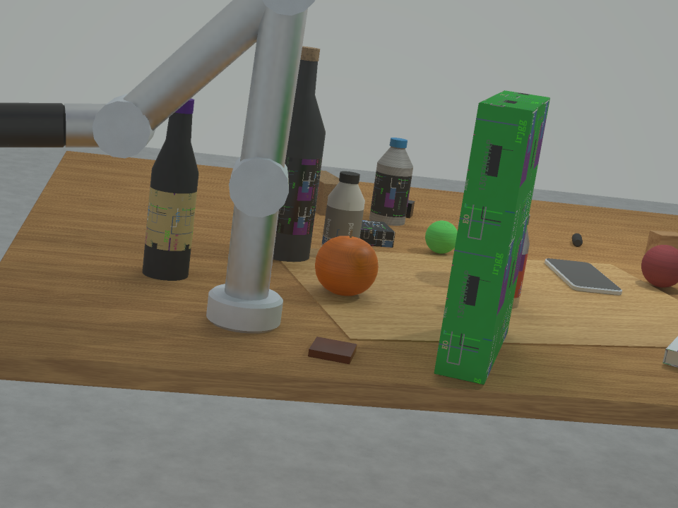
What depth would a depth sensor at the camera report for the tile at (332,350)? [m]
1.189
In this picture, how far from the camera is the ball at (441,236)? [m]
1.696
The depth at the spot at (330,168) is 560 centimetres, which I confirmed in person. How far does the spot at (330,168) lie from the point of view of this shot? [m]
5.6
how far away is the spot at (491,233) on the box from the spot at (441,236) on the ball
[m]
0.527
